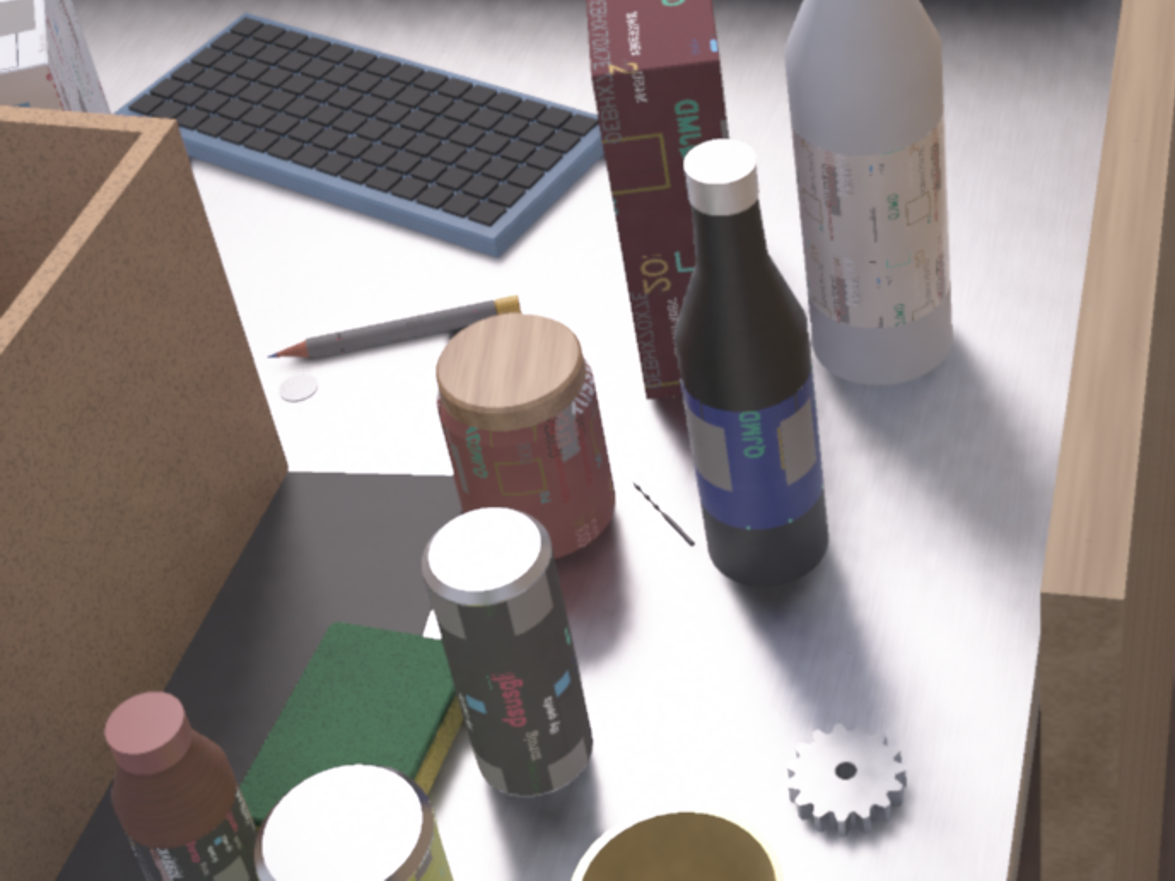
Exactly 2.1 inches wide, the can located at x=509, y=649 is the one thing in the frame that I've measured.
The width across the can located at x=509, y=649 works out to 2.1 inches.
